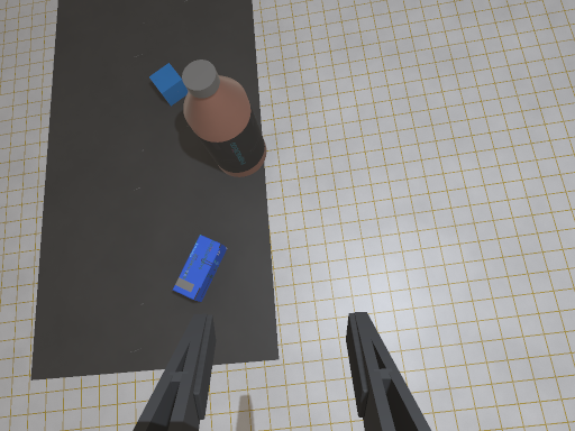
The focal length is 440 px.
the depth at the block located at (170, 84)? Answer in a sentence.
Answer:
The block located at (170, 84) is at a depth of 21 inches.
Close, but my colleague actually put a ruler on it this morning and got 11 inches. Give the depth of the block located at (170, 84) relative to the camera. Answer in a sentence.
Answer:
The depth at the block located at (170, 84) is 11 inches.
